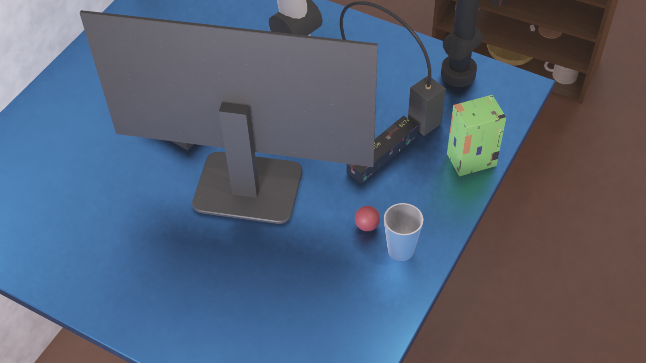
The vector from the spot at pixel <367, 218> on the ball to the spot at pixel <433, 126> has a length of 0.33m.
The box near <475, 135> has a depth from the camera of 1.95m.
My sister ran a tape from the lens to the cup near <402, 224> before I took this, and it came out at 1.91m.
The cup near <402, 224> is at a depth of 1.91m.
